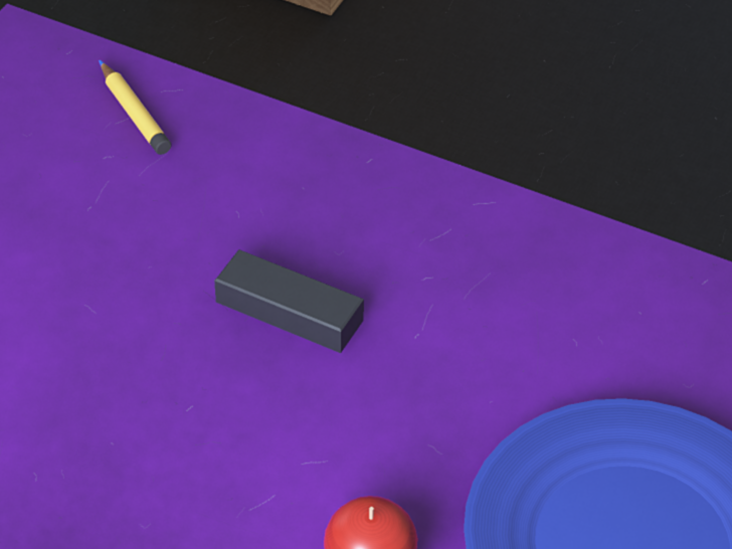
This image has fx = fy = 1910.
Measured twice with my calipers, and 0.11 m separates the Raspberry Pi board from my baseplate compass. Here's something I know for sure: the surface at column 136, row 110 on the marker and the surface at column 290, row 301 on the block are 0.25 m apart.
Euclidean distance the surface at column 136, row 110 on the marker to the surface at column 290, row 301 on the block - 0.25 m
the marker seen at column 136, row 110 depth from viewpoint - 1.52 m
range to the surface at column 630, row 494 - 1.29 m
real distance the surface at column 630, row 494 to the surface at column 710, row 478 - 0.06 m
